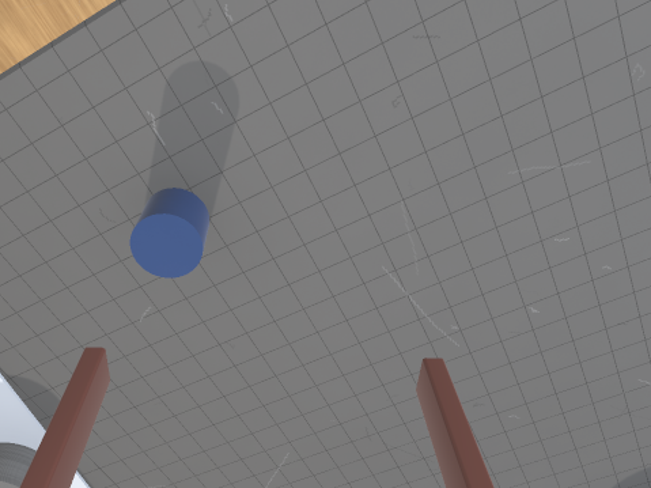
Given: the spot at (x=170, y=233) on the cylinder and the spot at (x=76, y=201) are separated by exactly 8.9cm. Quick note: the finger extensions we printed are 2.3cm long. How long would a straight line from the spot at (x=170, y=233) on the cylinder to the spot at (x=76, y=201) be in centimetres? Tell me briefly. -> Straight line: 8.9cm.
